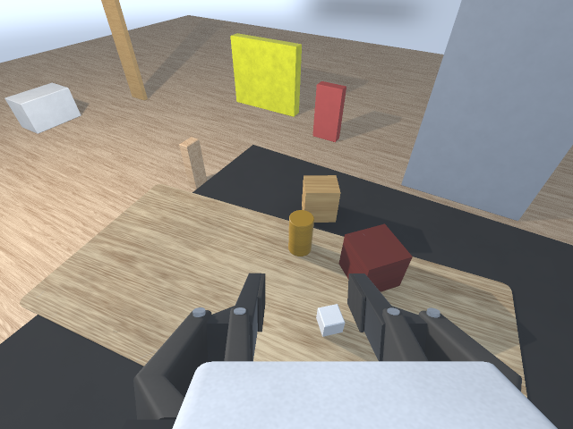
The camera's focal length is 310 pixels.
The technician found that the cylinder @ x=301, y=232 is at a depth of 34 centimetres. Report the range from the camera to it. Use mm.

340

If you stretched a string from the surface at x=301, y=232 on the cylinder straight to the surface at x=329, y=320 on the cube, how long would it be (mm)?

96

